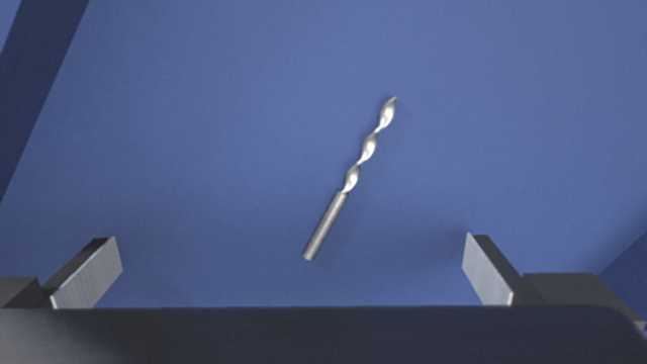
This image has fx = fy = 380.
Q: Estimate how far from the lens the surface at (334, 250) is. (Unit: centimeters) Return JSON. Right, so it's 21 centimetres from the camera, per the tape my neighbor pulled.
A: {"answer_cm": 21}
